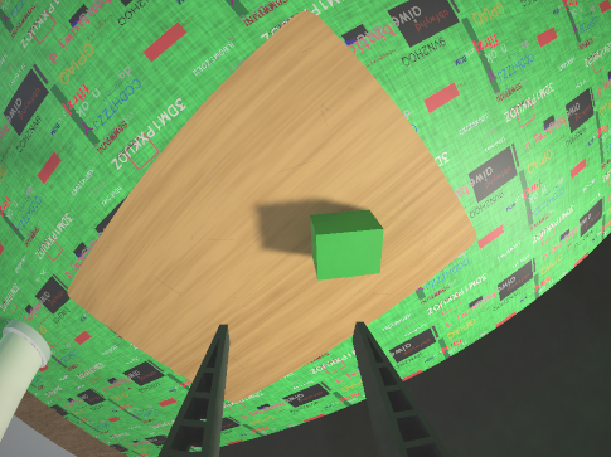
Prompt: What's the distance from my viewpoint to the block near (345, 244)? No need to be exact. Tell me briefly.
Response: Approximately 25 centimeters.

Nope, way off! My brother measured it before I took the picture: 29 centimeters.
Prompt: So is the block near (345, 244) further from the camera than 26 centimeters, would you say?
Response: yes

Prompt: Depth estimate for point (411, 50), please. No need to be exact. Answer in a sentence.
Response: That's 26 centimeters.

